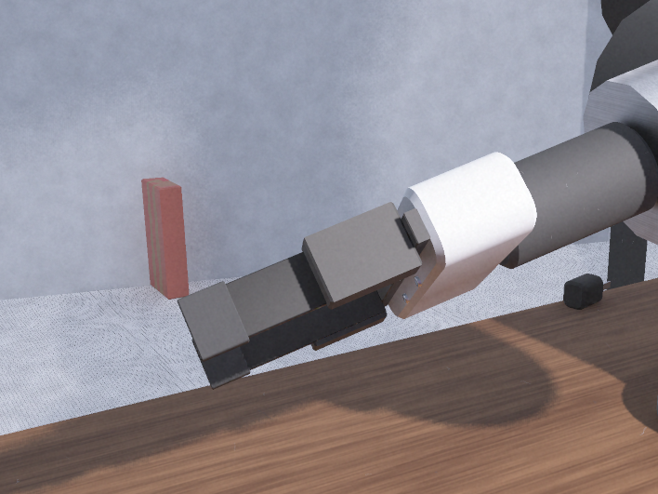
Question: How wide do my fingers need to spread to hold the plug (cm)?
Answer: roughly 2.7 cm

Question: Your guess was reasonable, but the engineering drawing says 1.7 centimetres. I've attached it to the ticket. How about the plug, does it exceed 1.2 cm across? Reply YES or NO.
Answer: YES

